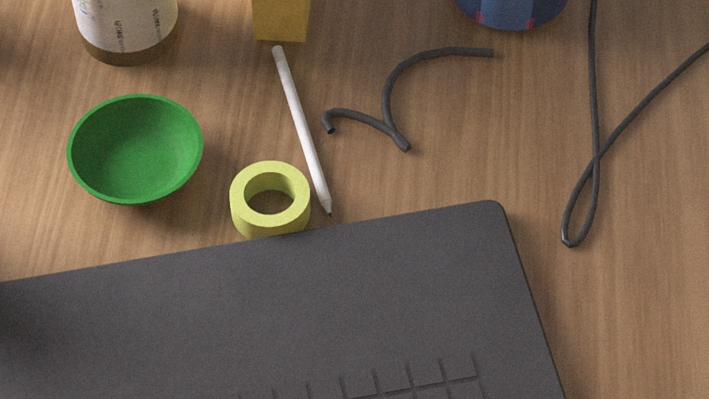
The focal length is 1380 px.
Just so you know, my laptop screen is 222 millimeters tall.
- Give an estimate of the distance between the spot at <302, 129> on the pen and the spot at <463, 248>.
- Roughly 134 millimeters.
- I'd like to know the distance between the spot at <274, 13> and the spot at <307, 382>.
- Roughly 263 millimeters.
